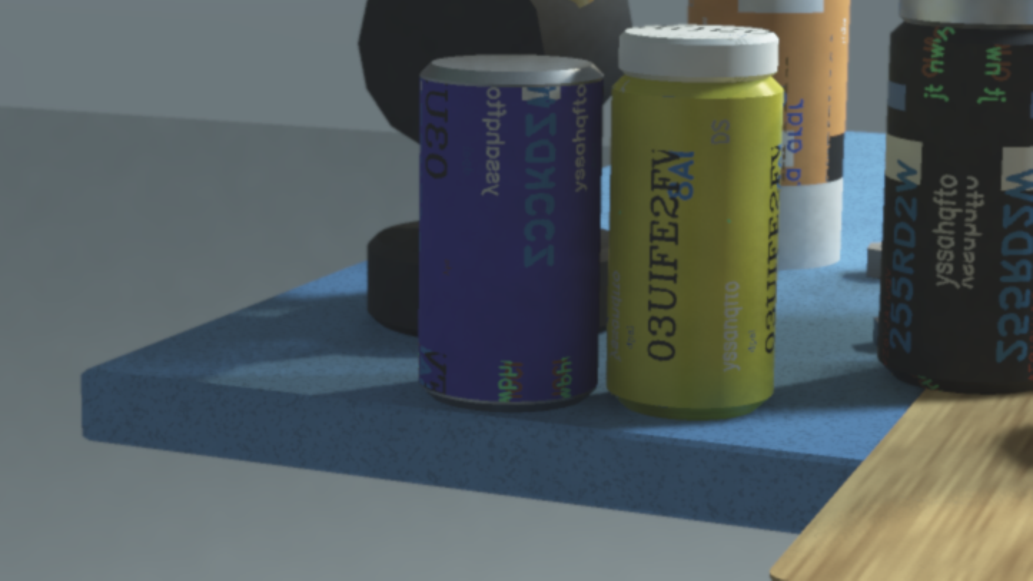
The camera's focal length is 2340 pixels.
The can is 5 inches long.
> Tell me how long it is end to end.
5 inches
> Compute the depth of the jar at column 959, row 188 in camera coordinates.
32.9 inches
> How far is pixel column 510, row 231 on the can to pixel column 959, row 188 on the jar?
6.4 inches
